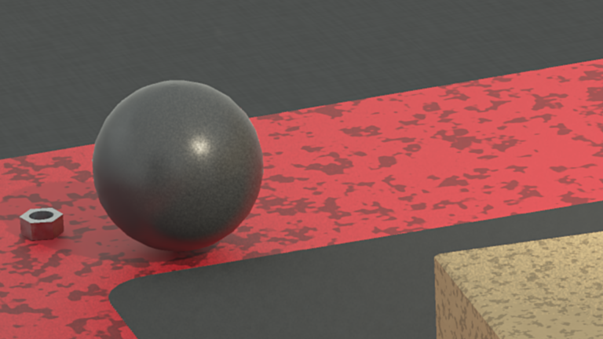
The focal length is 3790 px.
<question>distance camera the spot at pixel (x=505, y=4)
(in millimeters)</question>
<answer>3831 mm.</answer>
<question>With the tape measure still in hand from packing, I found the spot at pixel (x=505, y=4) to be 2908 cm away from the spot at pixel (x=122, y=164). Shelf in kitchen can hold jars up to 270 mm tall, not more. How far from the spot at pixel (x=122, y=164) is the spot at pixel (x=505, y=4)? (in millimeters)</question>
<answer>I think there's been a mix-up: it looks like 2908 mm, not 2908 cm.</answer>
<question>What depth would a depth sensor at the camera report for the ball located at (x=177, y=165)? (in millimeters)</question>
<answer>934 mm.</answer>
